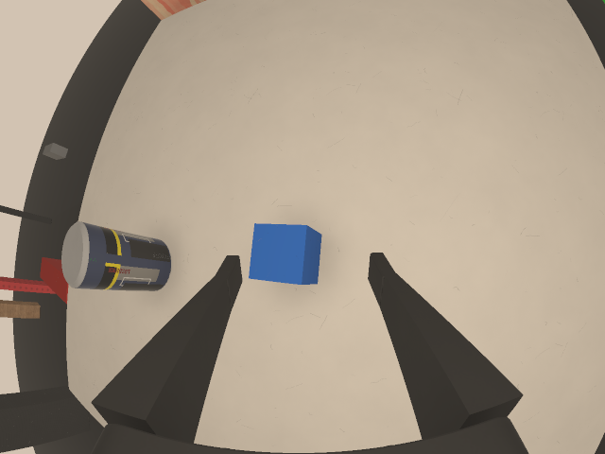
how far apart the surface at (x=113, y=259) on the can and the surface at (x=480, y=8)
543 millimeters
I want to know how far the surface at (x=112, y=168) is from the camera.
391 millimeters
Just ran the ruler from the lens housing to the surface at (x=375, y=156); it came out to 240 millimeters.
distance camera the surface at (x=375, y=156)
240 millimeters
